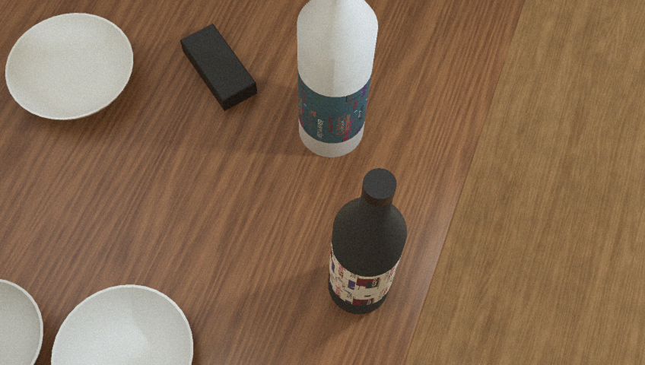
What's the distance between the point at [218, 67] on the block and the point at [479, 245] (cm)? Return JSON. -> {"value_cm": 99.2}
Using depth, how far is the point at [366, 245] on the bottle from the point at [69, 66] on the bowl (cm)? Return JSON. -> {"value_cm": 55.9}
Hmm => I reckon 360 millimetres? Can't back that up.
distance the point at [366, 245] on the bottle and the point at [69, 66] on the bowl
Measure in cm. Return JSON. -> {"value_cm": 55.9}
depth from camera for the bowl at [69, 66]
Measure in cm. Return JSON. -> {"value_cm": 106.5}
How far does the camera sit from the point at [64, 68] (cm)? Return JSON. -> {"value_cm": 106.3}
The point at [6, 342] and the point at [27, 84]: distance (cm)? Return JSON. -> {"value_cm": 35.2}
